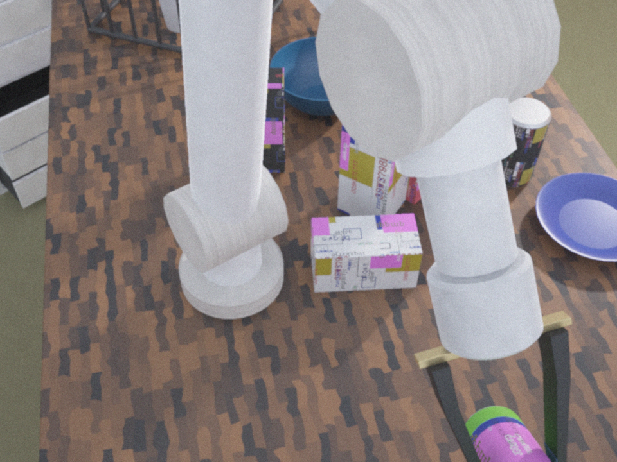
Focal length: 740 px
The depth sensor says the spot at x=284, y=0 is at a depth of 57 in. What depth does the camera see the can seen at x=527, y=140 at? 40.9 in
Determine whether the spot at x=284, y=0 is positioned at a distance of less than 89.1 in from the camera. yes
